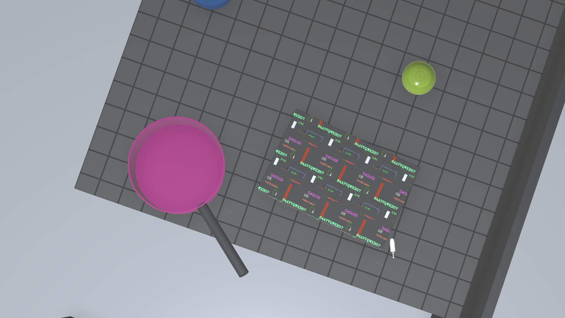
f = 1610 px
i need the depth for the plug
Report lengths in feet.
11.1 ft or so.
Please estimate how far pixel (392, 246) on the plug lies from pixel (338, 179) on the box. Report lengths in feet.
Estimated: 0.6 ft.
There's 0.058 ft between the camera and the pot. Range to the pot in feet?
It looks closer to 11.2 ft, so I'd double-check that 0.058 ft.
